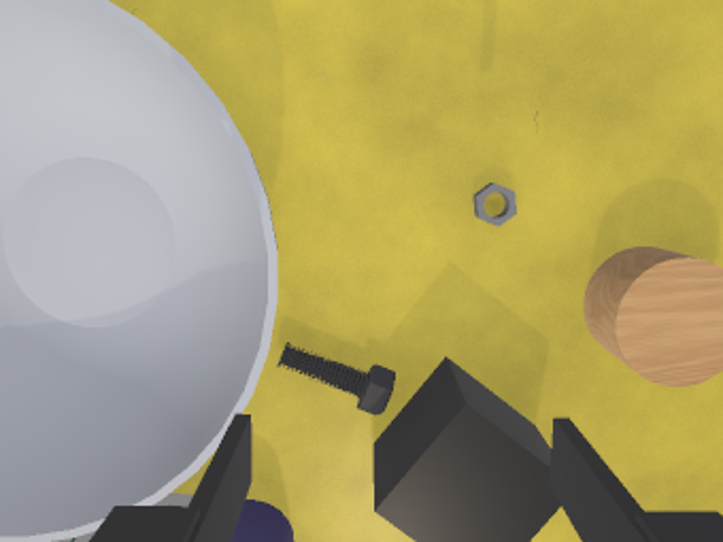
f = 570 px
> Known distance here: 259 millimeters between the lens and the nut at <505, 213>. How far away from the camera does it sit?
259 millimeters
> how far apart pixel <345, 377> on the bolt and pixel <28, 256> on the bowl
roughly 156 millimeters
